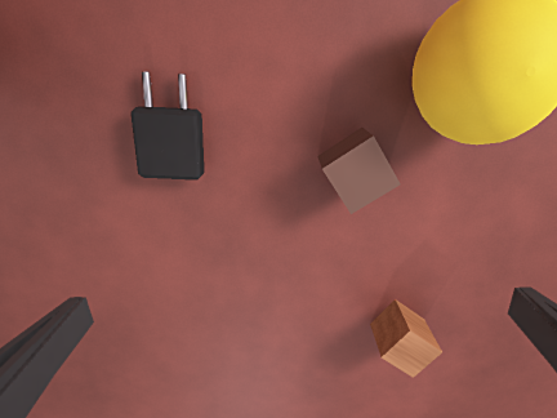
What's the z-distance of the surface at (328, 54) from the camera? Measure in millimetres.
205 mm from the camera.
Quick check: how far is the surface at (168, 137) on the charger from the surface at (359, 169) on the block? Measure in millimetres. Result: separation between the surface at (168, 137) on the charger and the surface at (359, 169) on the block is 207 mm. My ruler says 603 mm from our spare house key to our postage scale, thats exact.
It comes to 207 mm.
